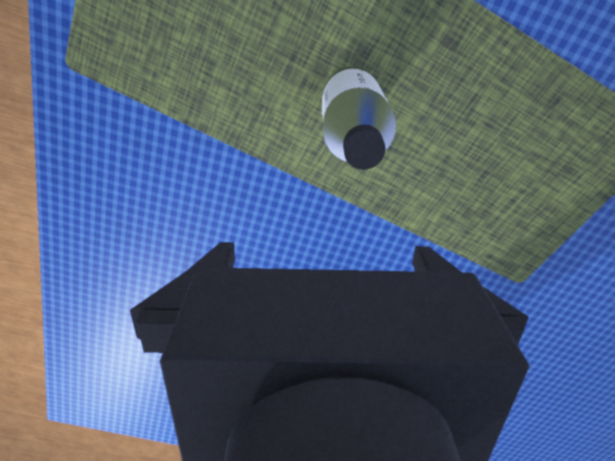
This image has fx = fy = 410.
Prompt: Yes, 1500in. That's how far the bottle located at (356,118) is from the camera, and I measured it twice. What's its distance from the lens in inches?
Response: I think there's been a mix-up: it looks like 12in, not 1500in.

